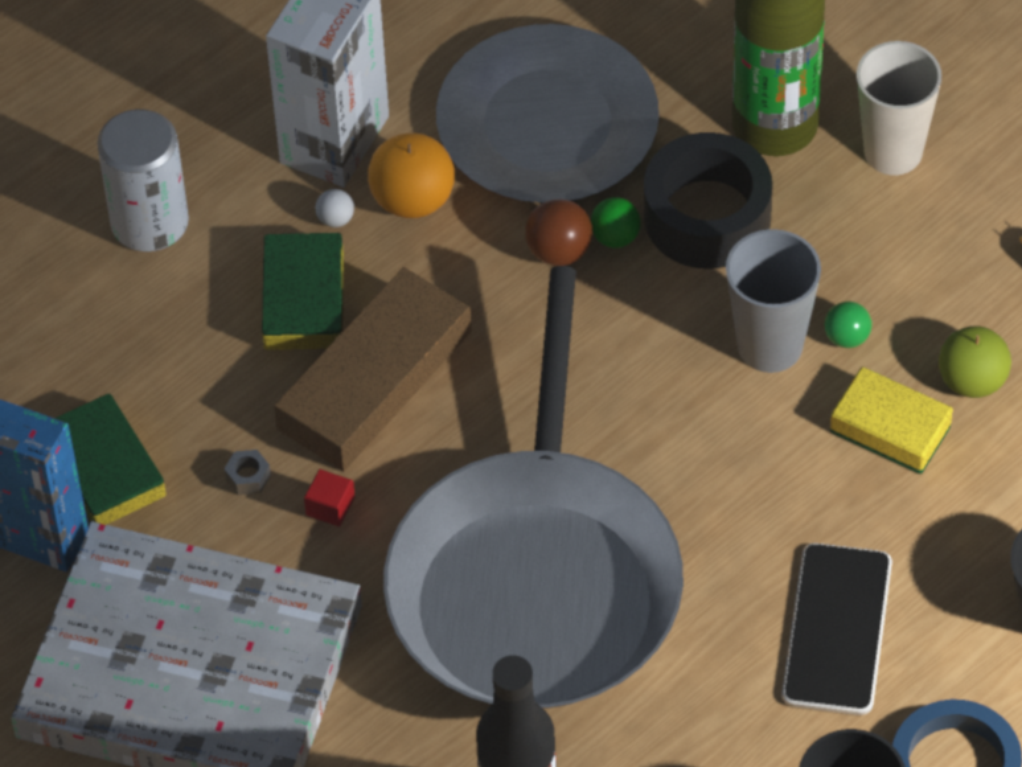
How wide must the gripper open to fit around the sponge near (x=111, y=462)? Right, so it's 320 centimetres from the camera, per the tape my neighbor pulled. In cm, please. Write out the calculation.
Depth ≈ 320.0 cm (your figure)
Edge pixels: (78, 472), (140, 442)
Apparent span = sqrt((140 - 78)^2 + (472 - 442)^2) = 69 px
Focal length ≈ 4490 px
Physical span = depth * apparent span / focal length = 320.0 * 69 / 4490 = 4.9 cm
